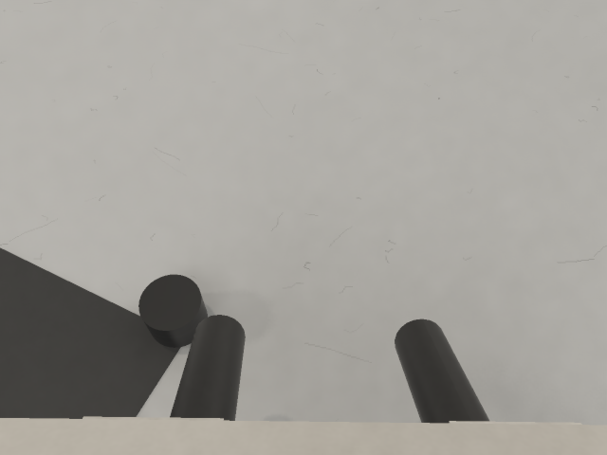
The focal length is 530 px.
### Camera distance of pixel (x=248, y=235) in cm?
18.7 centimetres

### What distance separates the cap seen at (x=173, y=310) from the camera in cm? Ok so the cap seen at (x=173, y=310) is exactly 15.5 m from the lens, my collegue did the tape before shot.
Roughly 15.5 centimetres. The 15.5 m figure must have the wrong number or unit.

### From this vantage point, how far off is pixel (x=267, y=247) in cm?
18.4 centimetres

